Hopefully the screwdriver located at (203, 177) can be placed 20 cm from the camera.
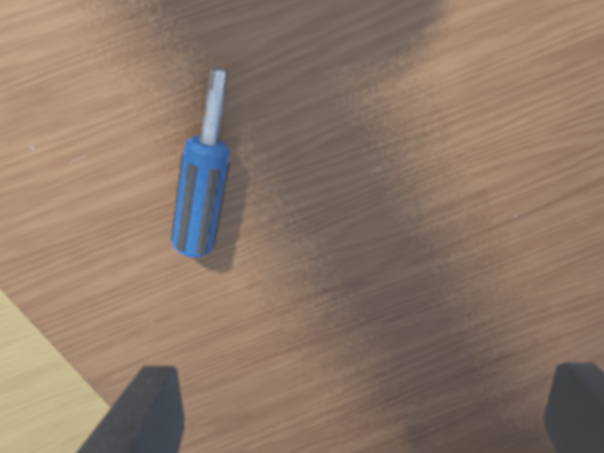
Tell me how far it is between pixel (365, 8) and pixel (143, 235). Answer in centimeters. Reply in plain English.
Around 17.6 cm, point to point.

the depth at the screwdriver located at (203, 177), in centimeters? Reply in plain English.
Close to 25.4 cm.

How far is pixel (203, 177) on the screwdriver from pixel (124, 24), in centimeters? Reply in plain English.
Roughly 7.9 cm in a straight line.

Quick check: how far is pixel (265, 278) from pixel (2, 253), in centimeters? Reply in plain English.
approx 15.5 cm

